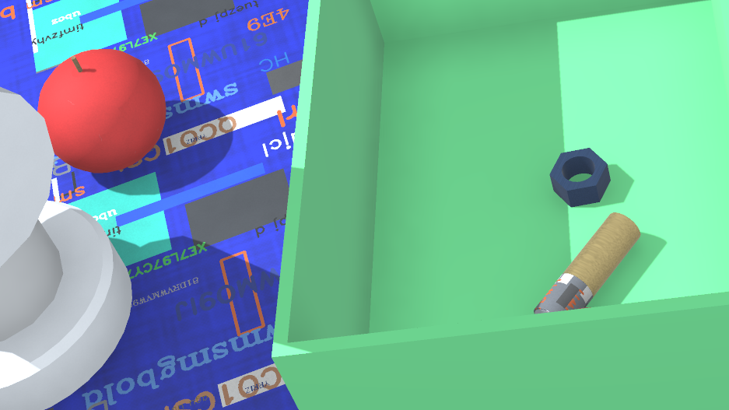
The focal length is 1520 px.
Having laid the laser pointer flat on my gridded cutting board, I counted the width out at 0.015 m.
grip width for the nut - 0.029 m.
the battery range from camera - 0.72 m.
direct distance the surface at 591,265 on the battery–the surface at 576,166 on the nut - 0.074 m.
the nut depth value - 0.779 m.
